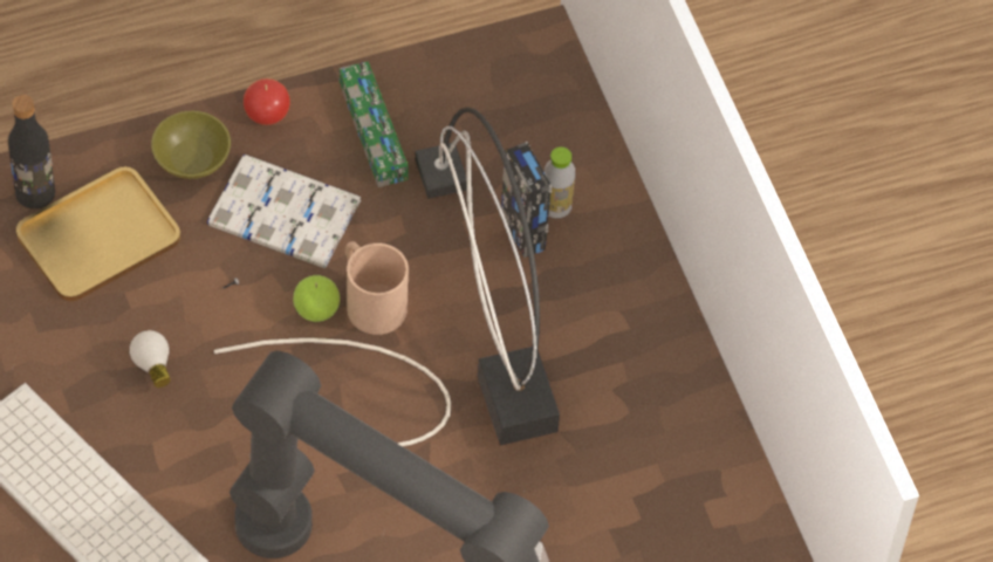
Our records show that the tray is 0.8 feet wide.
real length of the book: 0.7 feet.
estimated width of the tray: 0.8 feet.
